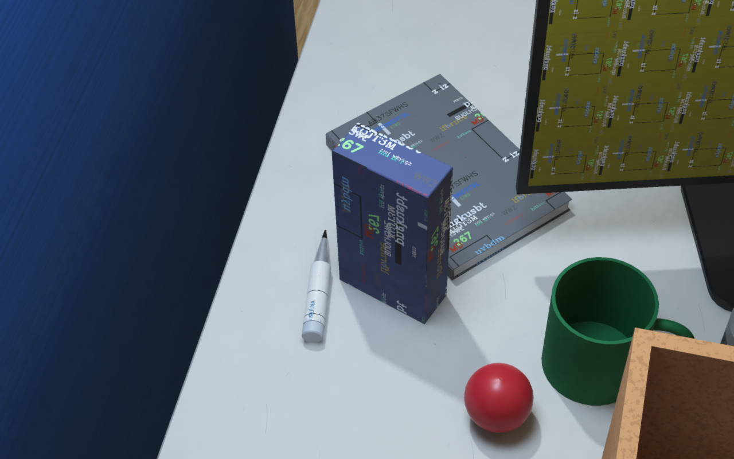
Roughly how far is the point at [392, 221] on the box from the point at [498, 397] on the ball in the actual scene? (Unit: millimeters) 166 millimeters
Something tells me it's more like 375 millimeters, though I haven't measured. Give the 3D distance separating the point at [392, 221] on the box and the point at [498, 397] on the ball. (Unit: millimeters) 166 millimeters
